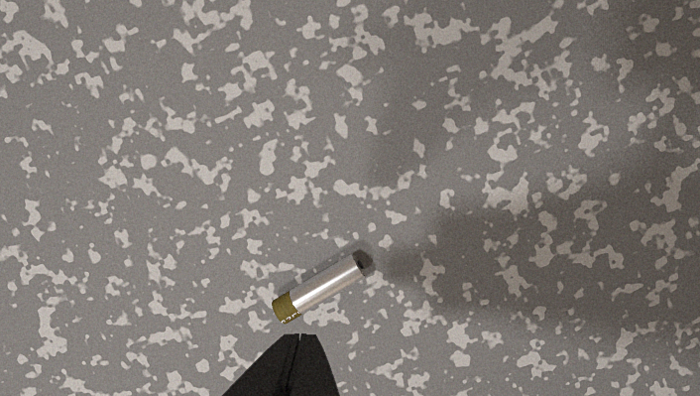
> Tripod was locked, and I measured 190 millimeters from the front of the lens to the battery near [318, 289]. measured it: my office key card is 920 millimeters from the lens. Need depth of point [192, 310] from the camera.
205 millimeters
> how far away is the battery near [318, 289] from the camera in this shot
190 millimeters
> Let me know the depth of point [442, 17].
184 millimeters
